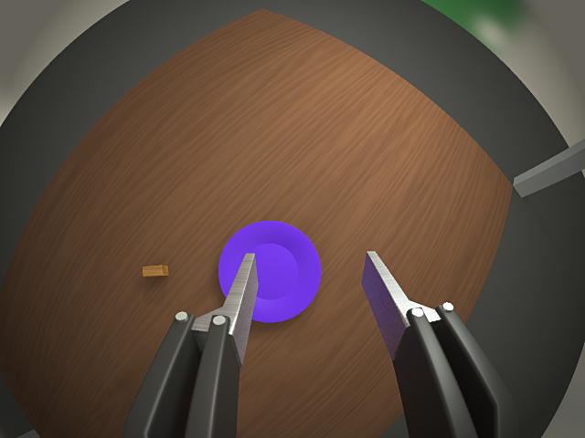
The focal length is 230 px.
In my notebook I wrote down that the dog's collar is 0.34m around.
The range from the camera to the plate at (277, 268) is 0.42m.
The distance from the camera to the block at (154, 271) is 0.38m.
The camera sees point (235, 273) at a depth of 0.41m.
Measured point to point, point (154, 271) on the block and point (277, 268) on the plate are 0.24m apart.
